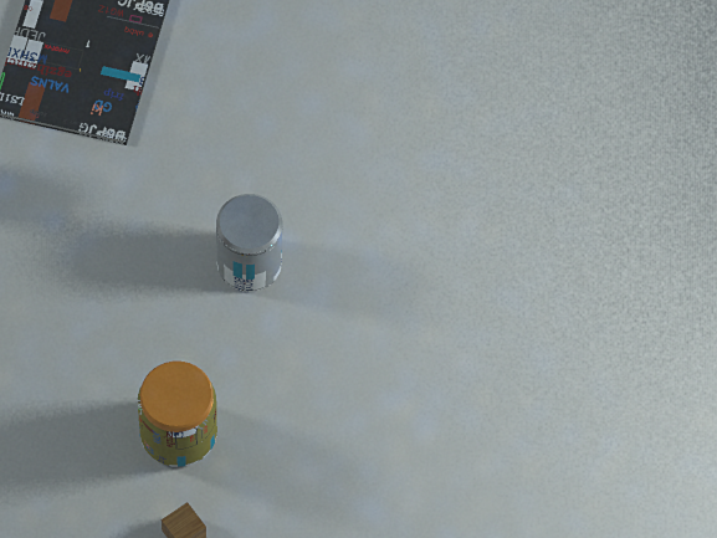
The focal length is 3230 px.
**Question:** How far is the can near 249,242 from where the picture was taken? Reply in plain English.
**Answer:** It's 3.58 metres away.

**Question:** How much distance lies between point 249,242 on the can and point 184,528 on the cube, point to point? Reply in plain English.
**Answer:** They're about 0.33 metres apart.

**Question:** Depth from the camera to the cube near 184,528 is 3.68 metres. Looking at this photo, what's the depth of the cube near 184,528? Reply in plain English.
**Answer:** No need to estimate: it's 3.68 metres.

